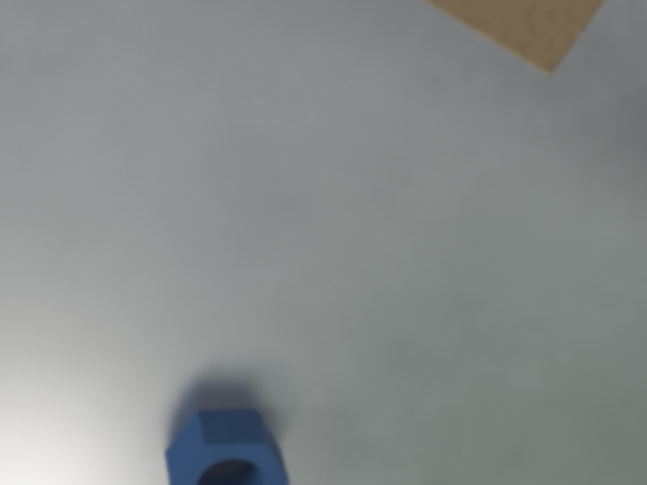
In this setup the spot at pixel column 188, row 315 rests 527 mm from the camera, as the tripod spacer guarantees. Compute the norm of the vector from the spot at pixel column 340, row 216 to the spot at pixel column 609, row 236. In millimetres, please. ~125 mm
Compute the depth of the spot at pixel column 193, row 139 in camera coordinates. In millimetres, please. ~487 mm
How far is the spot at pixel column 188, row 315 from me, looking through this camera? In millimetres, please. 527 mm
